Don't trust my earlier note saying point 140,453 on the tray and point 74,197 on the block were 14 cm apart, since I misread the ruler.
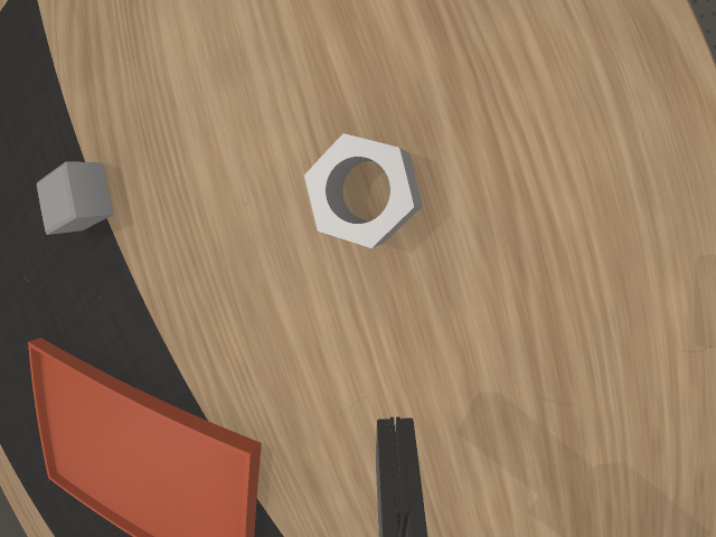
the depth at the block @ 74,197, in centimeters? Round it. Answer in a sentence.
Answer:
I'd say 17 cm.
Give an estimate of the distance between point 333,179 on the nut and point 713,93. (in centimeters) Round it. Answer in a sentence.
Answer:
They're about 14 cm apart.
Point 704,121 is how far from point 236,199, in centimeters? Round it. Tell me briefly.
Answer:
17 cm
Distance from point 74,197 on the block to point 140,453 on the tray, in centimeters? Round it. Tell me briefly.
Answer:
roughly 13 cm
